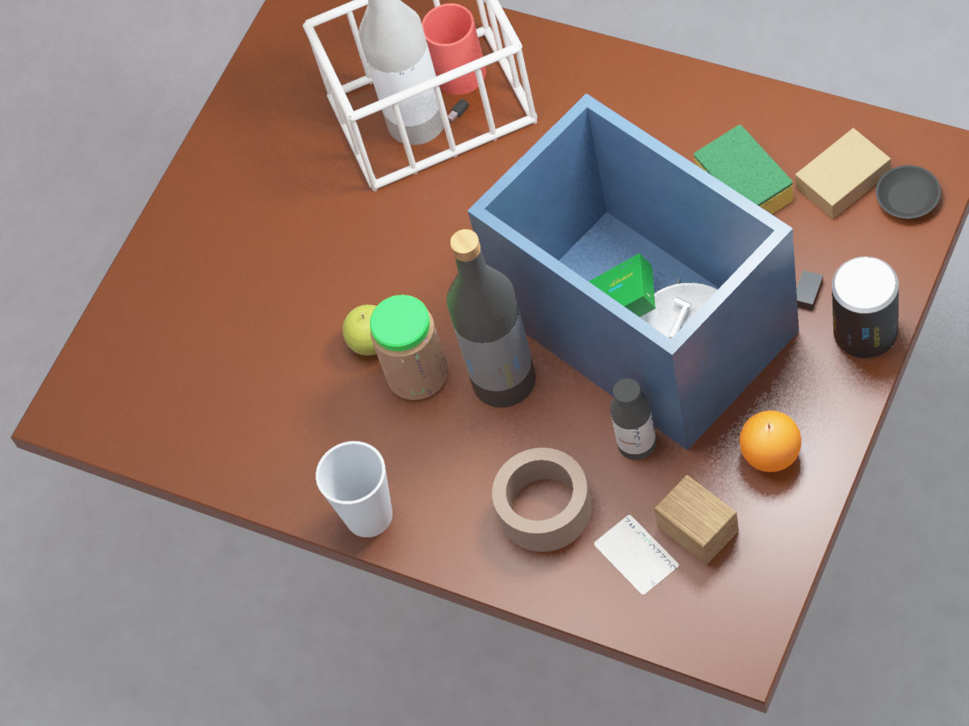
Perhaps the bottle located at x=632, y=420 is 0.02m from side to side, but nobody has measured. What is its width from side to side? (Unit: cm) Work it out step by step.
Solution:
Distance from the camera ~ 262.3 cm
Edges: (613, 422), (651, 415)
Size in pixels = sqrt((651 - 613)**2 + (422 - 415)**2) = 39 px
Focal length ~ 2370 px
Actual size = distance from the camera * size in pixels / focal length = 262.3 * 39 / 2370 = 4.3 cm
